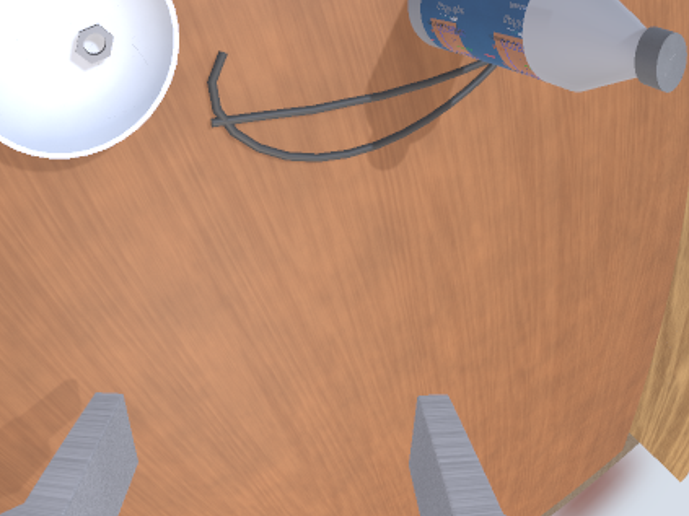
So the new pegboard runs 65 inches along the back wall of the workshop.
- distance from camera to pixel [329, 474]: 22.2 inches
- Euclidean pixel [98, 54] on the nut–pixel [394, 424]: 18.5 inches
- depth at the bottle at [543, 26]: 9.6 inches
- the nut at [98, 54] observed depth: 10 inches
